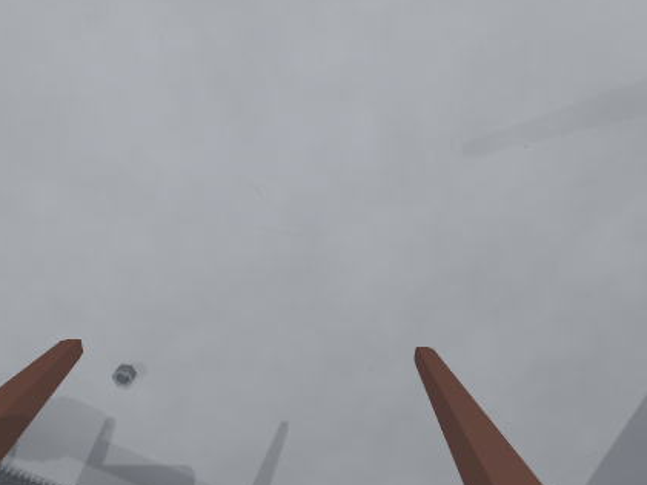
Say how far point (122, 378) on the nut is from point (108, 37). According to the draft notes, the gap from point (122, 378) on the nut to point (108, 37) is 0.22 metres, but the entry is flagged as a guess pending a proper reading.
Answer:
about 0.16 metres
